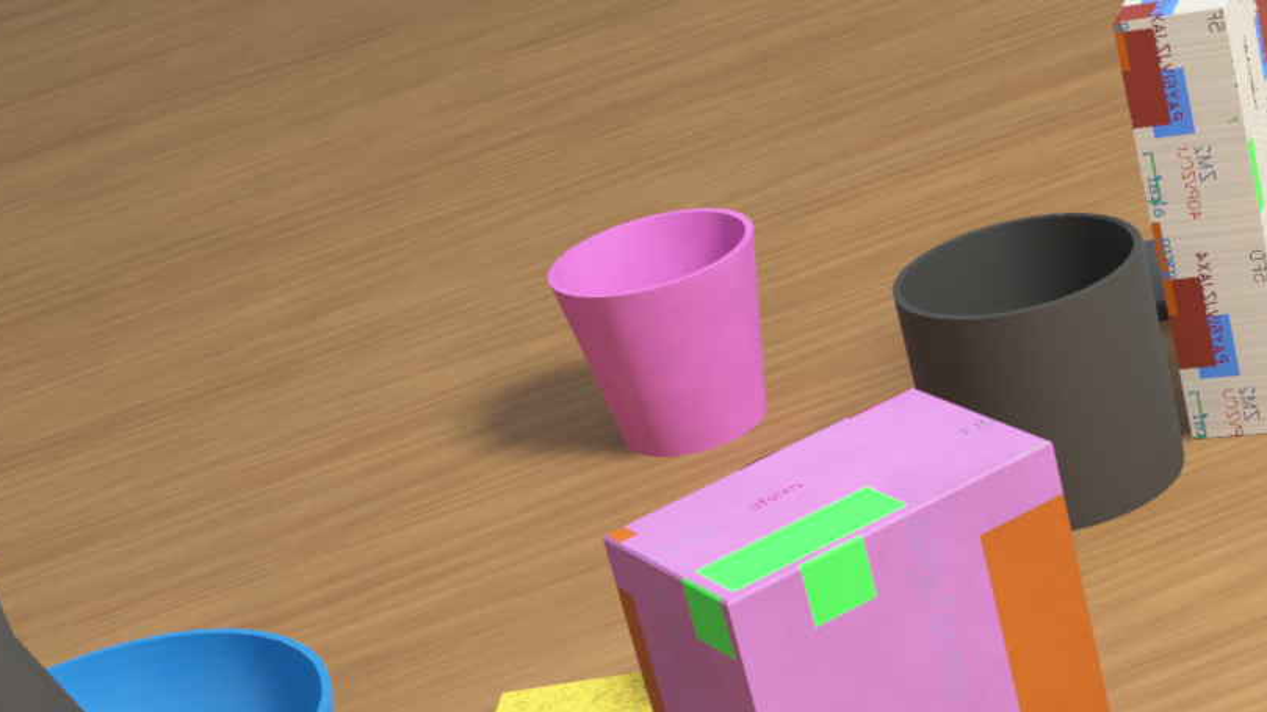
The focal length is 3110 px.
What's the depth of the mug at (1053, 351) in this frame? 1.054m
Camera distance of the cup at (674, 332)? 1.197m
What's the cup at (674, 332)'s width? 0.07m
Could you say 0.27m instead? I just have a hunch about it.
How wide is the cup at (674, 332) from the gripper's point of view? 0.07m
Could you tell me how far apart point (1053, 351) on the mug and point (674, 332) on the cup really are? 0.189m
